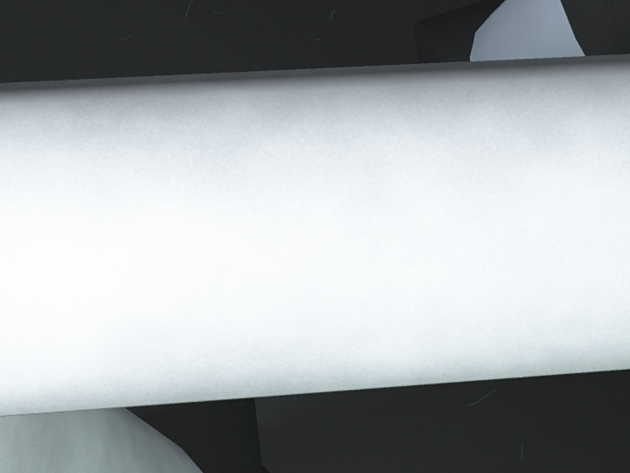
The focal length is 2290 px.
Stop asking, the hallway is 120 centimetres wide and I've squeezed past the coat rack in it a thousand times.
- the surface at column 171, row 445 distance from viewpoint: 96.9 centimetres
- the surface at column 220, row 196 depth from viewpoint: 54.9 centimetres
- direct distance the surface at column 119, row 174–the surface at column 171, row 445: 43.4 centimetres
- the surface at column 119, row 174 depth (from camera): 54.7 centimetres
